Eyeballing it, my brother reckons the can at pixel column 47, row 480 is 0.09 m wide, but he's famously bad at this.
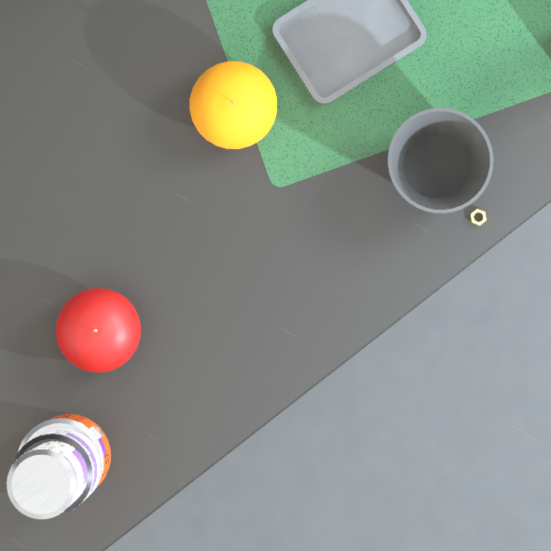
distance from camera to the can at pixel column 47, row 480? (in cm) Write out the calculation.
Real size ~ 5.2 cm
Edge pixels: (22, 455), (71, 503)
Size in the image = sqrt((71 - 22)**2 + (503 - 455)**2) = 69 px
Focal length ~ 2800 px
Depth = focal length * real size / size in the image = 2800 * 5.2 / 69 = 211.0 cm
